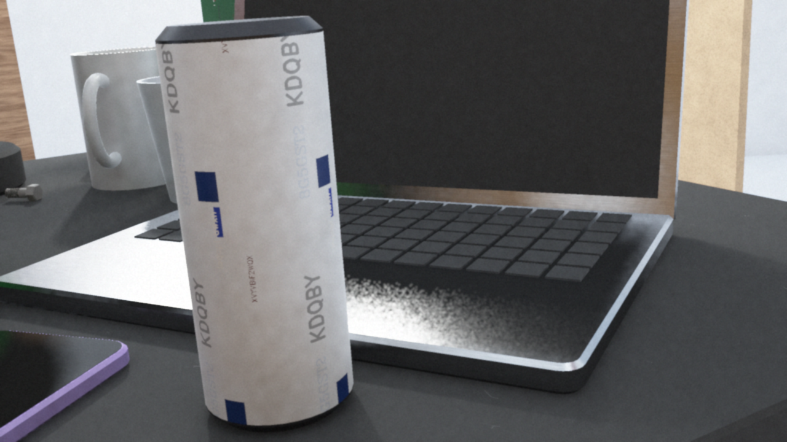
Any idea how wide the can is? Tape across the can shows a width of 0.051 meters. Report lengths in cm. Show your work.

Physical span ≈ 5.1 cm, as given
There's nothing to calculate: the width is 5.1 cm.
